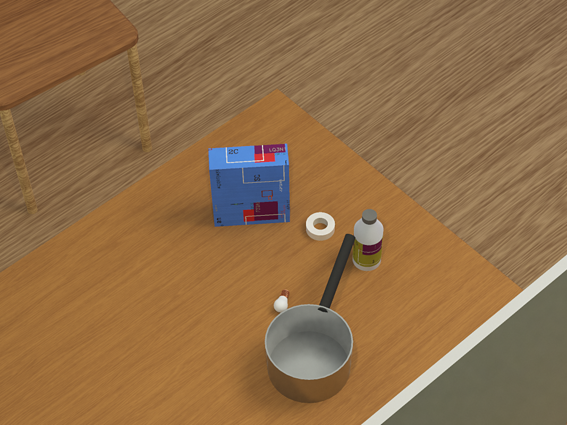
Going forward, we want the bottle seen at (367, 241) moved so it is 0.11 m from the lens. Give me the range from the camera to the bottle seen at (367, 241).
2.6 m.
